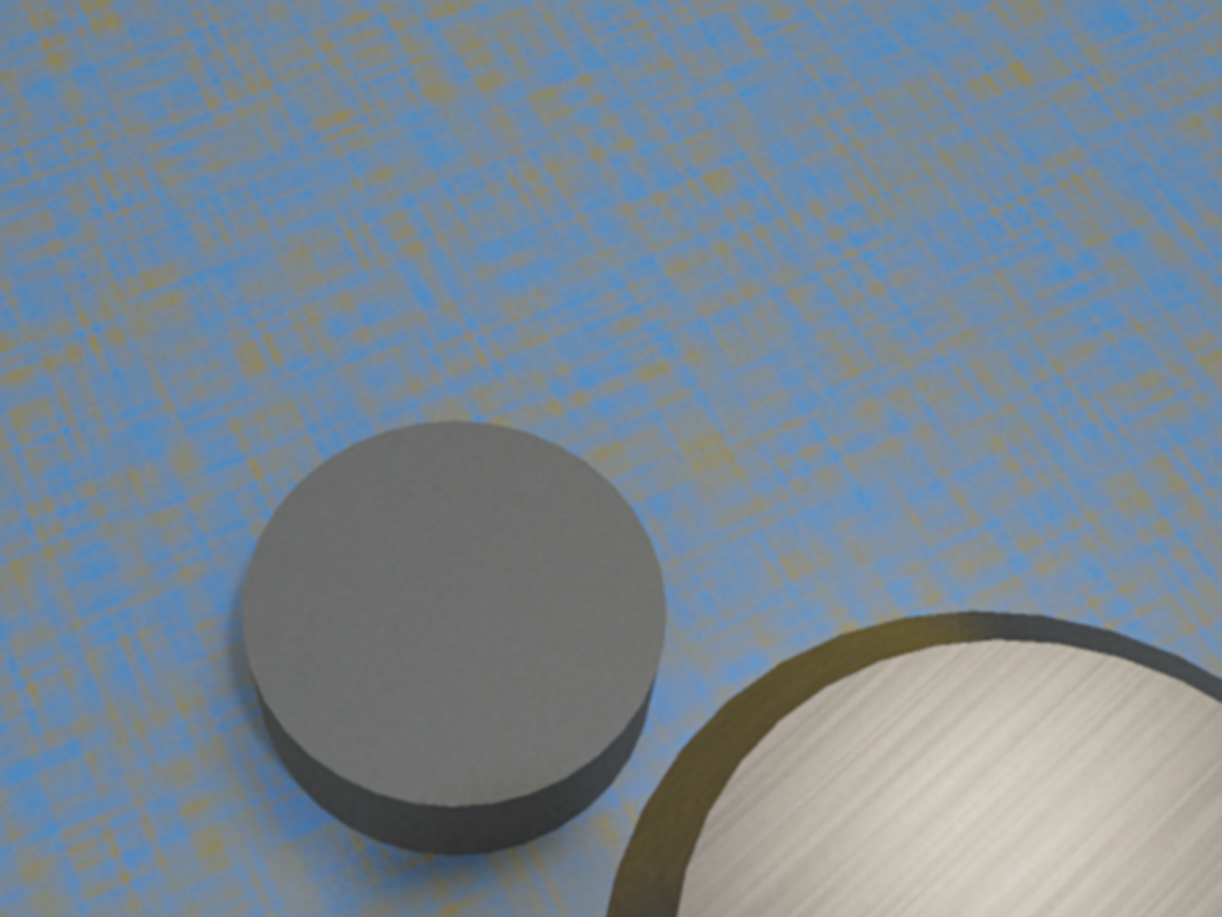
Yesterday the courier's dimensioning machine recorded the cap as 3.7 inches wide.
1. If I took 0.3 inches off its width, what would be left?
3.4 inches
